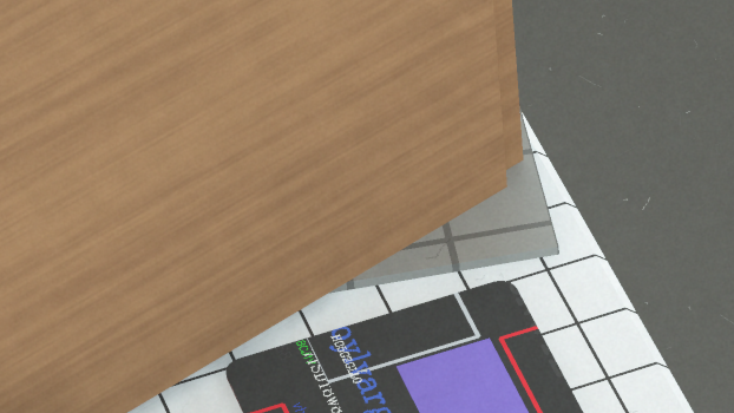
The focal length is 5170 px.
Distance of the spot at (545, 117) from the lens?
2312 millimeters
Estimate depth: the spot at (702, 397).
2182 millimeters
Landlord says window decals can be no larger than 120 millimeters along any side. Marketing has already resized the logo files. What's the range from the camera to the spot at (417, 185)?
912 millimeters
